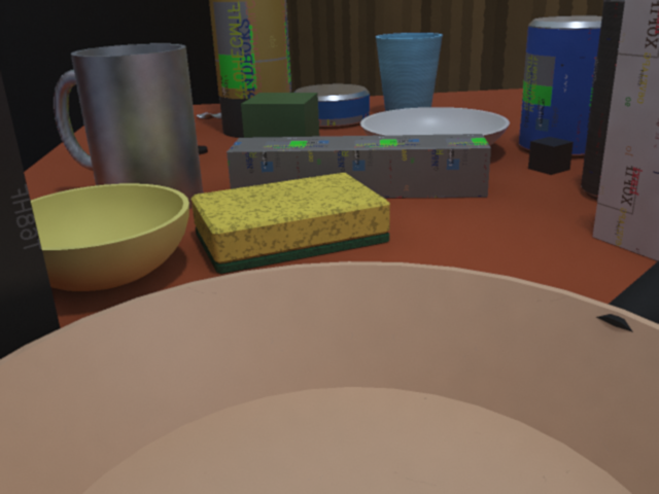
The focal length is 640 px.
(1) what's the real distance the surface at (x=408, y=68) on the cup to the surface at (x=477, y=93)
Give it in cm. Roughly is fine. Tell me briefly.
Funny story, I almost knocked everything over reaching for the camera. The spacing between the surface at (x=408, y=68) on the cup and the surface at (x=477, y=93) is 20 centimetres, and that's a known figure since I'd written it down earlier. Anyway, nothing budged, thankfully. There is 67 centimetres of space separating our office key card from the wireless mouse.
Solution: According to the information above, 20 centimetres.
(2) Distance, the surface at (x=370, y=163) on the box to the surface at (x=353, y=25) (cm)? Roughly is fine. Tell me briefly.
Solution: Straight line: 345 centimetres.
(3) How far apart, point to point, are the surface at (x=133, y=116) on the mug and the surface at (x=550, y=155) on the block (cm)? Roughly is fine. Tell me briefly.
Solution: 31 centimetres
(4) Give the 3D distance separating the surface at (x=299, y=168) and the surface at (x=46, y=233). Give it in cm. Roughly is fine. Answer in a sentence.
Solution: I get 17 centimetres.
